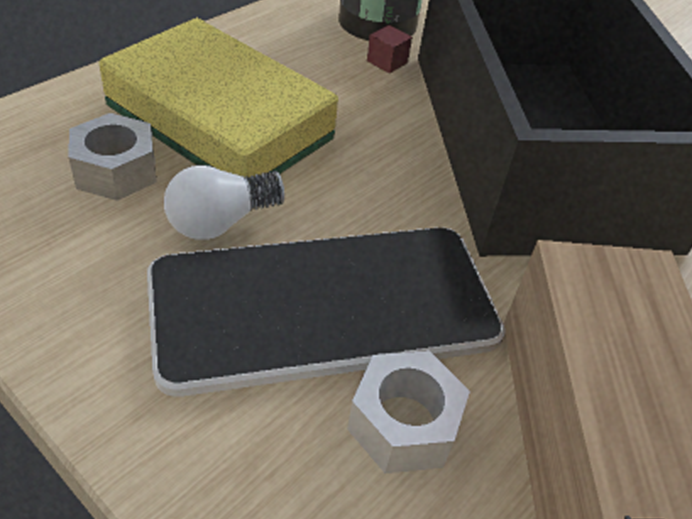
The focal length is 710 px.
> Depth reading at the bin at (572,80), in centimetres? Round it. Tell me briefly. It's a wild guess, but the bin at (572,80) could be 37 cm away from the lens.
45 cm from the camera.
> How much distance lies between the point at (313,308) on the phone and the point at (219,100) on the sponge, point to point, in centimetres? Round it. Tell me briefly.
Just about 13 cm.
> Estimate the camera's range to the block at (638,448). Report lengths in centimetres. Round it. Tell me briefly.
22 cm.
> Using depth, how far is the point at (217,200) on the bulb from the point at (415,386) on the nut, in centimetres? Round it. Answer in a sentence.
It's about 12 cm.
